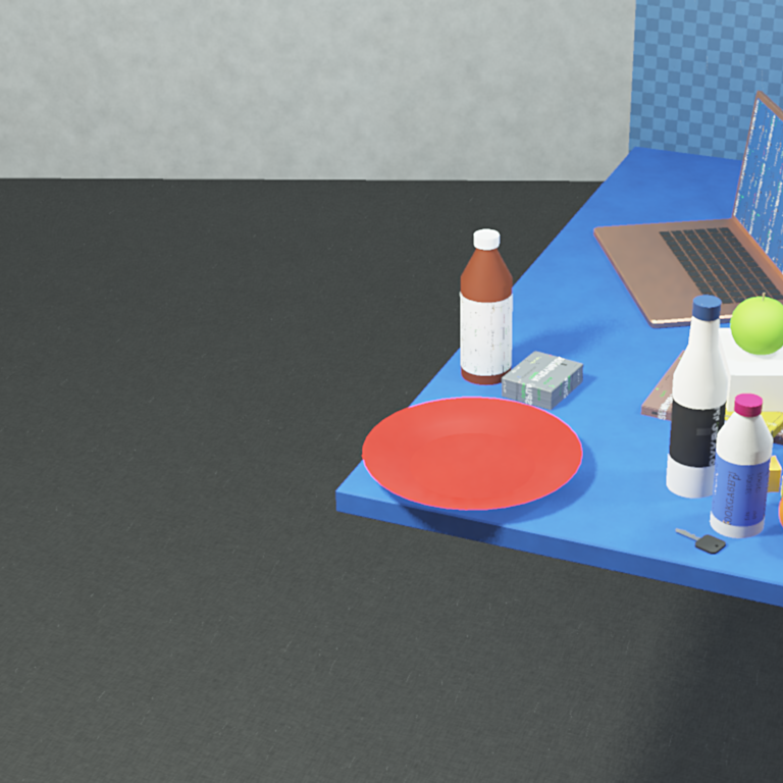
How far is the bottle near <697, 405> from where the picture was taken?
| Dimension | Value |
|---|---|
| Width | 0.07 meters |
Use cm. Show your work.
Actual size = 7.0 cm (from the question)
Endpoints: (673, 394), (726, 399)
Size in the image = √((726 - 673)² + (399 - 394)²) = 53 px
Focal length ≈ 1580 px
Depth = focal length · actual size / size in the image = 1580 · 7.0 / 53 = 208.7 cm
